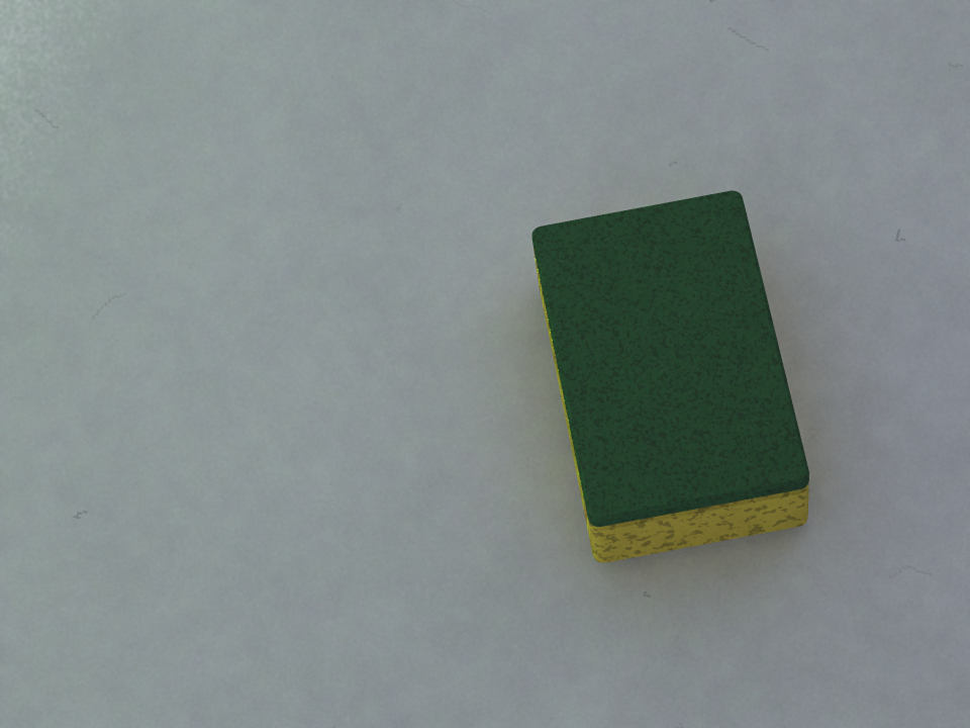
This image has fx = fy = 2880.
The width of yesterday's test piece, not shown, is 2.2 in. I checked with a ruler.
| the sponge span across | 2.6 in |
